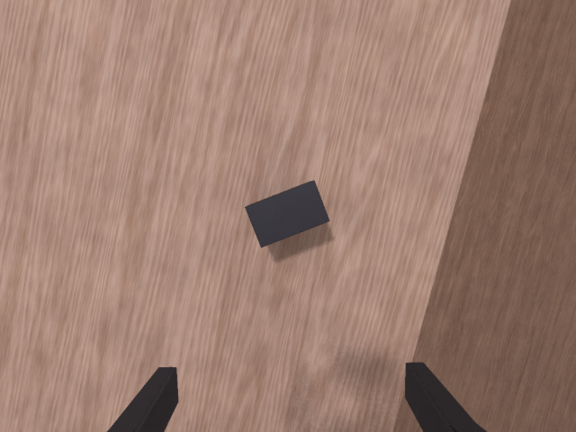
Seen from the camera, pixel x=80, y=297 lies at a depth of 38.9 centimeters.
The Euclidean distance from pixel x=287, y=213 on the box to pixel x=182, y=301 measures 17.4 centimeters.
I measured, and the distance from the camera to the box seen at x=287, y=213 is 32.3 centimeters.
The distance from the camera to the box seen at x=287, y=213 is 32.3 centimeters.
